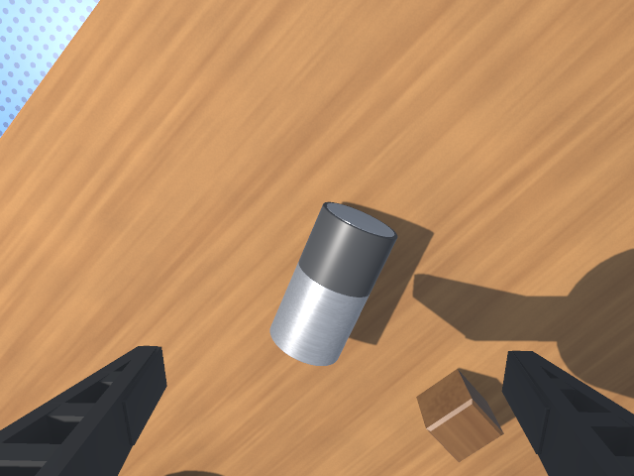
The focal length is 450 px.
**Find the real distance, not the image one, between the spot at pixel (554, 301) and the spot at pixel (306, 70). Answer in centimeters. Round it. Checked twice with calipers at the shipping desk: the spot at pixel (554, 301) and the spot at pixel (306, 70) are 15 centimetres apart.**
15 centimetres

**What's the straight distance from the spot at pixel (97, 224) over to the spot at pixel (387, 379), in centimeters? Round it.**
15 centimetres

